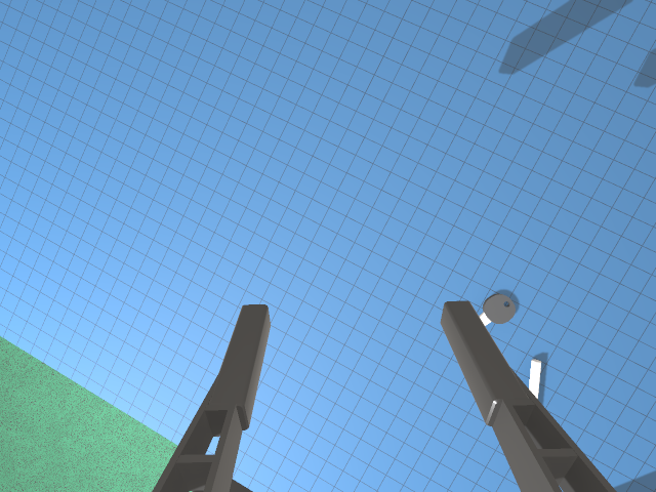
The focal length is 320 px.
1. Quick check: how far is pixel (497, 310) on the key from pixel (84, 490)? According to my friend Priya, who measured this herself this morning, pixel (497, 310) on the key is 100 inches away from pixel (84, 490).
100 inches
